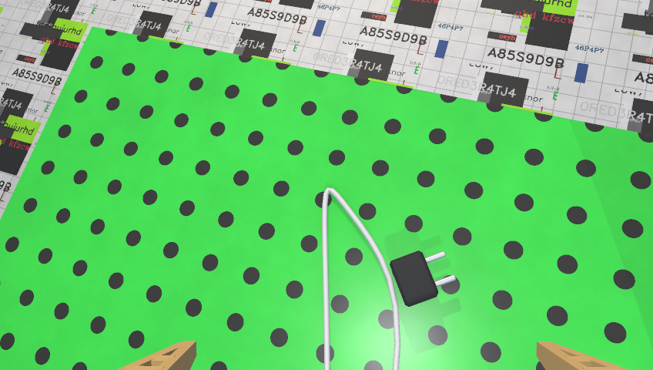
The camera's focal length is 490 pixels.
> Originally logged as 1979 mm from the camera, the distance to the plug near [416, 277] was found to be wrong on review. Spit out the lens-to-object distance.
Roughly 367 mm.
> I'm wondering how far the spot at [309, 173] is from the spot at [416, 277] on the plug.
It comes to 129 mm.
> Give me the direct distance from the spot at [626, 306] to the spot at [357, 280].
About 194 mm.
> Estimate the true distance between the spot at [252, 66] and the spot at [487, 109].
About 217 mm, straight-line.
